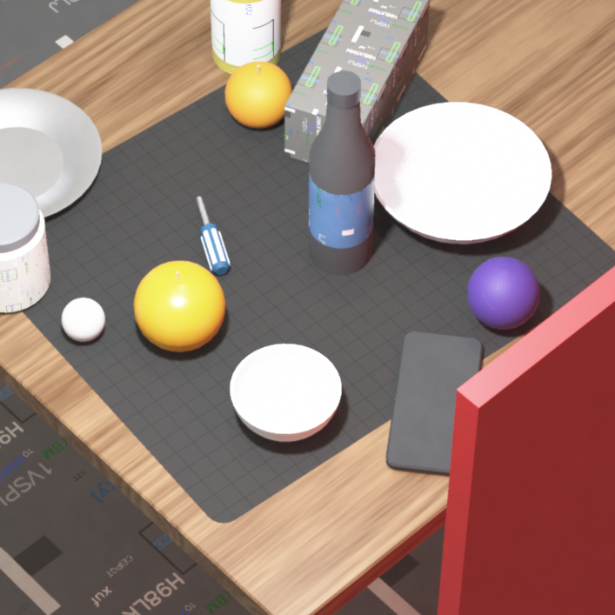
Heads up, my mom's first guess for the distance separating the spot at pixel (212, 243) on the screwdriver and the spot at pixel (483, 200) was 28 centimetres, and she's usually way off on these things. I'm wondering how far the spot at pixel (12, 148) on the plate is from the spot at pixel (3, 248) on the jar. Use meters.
Straight-line distance, the spot at pixel (3, 248) on the jar to the spot at pixel (12, 148) on the plate: 0.22 metres.

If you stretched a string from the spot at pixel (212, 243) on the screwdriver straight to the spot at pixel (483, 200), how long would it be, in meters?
Going straight from the spot at pixel (212, 243) on the screwdriver to the spot at pixel (483, 200) covers 0.27 metres.

